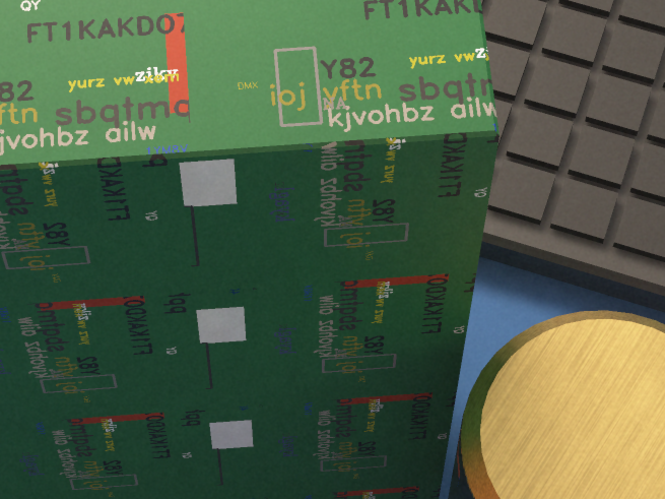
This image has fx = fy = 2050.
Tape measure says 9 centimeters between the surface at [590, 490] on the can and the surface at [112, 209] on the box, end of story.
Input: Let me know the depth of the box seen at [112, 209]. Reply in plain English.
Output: The depth is 29 centimeters.
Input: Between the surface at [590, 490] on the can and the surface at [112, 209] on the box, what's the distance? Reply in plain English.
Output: From what you told me, 9 centimeters.
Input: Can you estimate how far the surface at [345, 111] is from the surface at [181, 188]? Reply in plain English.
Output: It comes to 2.6 centimeters.
